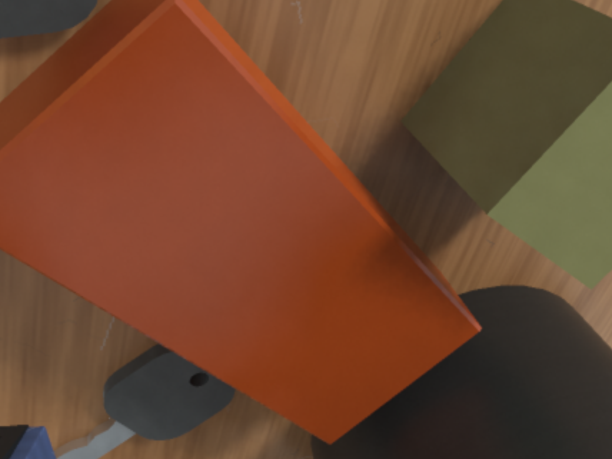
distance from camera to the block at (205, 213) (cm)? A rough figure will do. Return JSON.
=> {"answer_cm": 9}
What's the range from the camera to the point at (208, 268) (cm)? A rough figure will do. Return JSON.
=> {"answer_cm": 10}
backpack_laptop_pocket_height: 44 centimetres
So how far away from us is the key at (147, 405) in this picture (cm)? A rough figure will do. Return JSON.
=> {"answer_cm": 13}
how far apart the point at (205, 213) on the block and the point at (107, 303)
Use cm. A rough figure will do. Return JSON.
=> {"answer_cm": 2}
